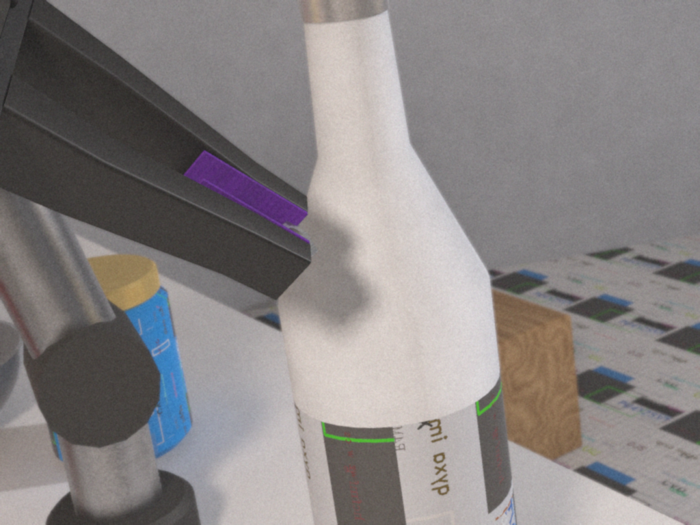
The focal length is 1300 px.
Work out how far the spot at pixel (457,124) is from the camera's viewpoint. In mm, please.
Its depth is about 3267 mm.
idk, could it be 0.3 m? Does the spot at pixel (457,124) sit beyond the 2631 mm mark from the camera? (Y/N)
Y
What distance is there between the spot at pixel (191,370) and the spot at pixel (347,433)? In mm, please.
Just about 473 mm.
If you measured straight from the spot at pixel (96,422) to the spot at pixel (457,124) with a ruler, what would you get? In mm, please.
Somewhere around 2715 mm.
